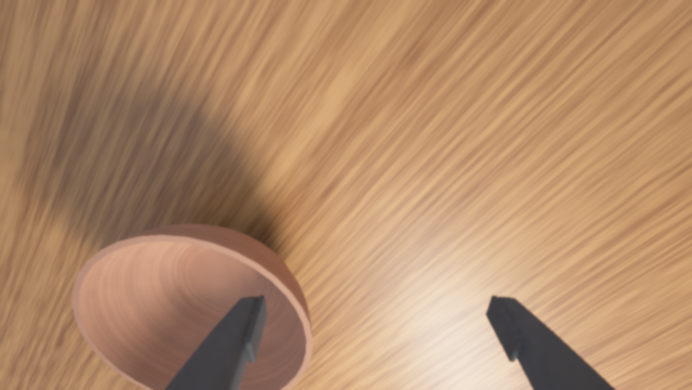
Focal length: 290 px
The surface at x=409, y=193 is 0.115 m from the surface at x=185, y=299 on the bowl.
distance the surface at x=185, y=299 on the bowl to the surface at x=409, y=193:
0.115 m.
